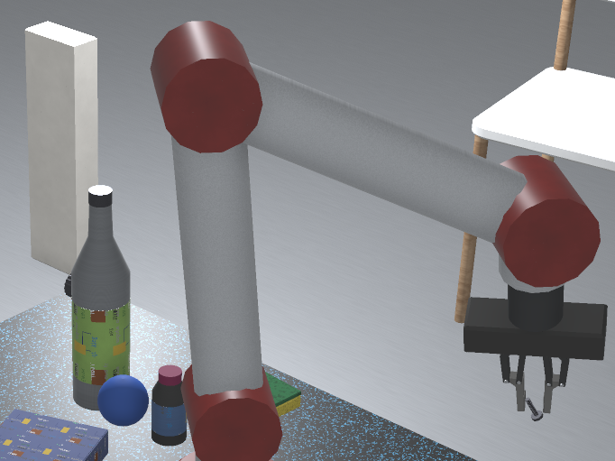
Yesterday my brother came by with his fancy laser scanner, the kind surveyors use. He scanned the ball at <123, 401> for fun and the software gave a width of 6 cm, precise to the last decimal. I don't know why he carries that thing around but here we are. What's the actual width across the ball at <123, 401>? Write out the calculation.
Real size: about 6.0 cm (your figure)
So the width is 6.0 cm.
